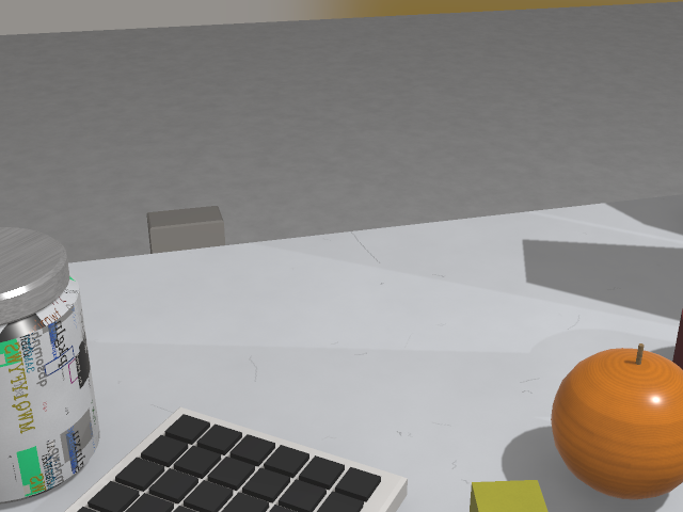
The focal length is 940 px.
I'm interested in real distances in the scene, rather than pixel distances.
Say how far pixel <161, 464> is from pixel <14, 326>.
~9.7 cm
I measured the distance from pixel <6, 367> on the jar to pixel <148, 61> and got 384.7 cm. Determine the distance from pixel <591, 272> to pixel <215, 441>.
~31.7 cm
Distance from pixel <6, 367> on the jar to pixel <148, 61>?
384.7 cm
